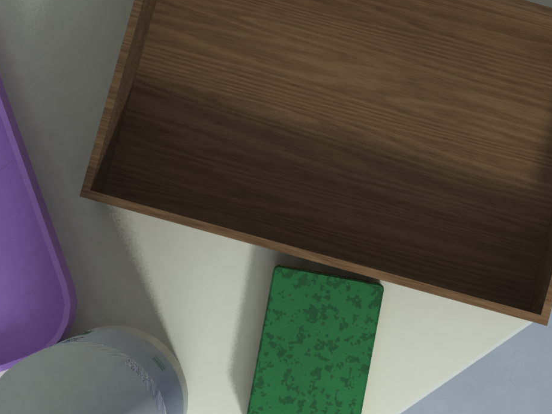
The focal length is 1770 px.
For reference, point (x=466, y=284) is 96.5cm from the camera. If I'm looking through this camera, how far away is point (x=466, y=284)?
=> 96.5cm.
